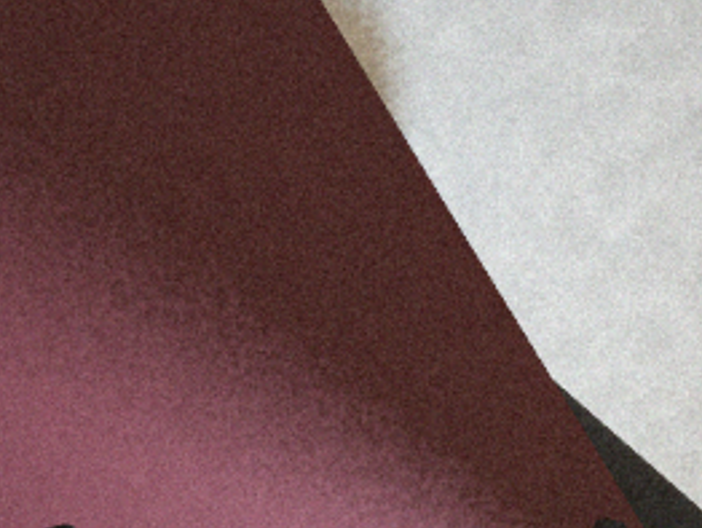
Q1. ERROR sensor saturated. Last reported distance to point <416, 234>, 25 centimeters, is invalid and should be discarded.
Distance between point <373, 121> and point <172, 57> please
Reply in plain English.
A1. Around 4.1 centimeters, point to point.

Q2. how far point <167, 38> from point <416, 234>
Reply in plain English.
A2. Looks like 6.3 centimeters.

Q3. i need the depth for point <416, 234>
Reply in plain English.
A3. I'd estimate 15.5 centimeters.

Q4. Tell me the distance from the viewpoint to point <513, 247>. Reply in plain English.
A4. The camera is 107.4 centimeters from point <513, 247>.

